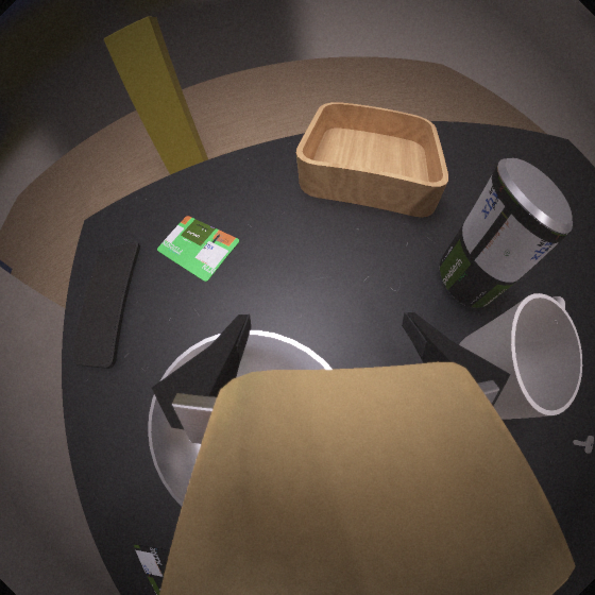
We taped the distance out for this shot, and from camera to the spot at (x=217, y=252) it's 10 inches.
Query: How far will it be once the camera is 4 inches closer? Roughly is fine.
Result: 6 inches
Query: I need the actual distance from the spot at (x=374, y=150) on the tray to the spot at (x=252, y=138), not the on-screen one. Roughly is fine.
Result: 76 inches
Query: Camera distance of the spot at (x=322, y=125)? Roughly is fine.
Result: 12 inches
